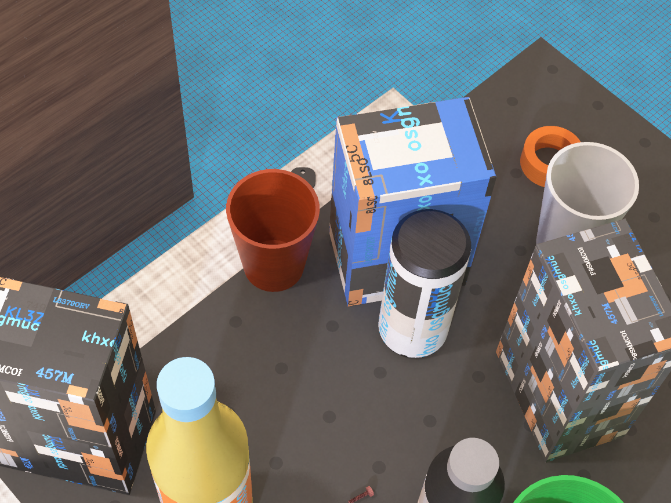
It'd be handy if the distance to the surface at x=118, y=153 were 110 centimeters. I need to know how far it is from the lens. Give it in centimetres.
144 centimeters
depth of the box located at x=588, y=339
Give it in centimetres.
70 centimeters
